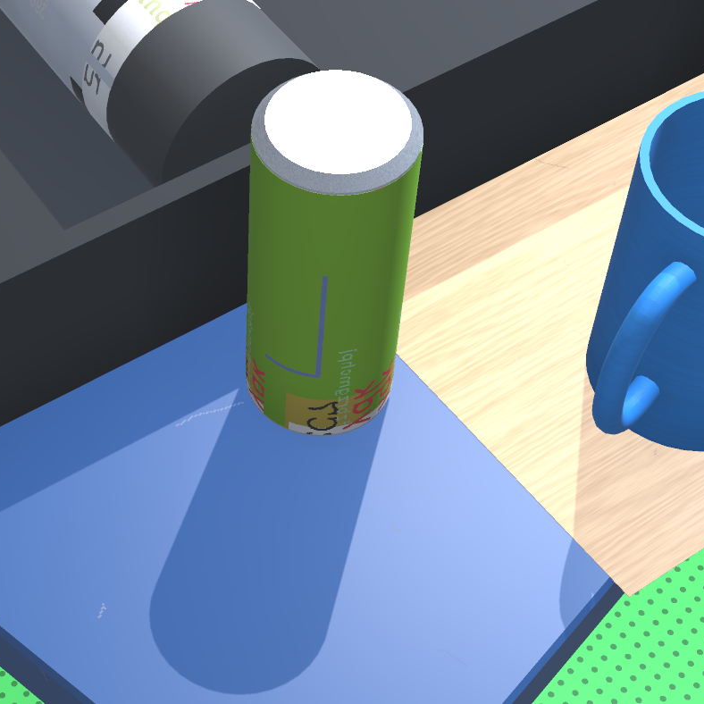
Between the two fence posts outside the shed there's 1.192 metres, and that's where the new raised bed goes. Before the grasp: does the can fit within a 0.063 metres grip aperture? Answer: Yes.
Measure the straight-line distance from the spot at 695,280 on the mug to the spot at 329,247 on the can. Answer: 0.118 metres.
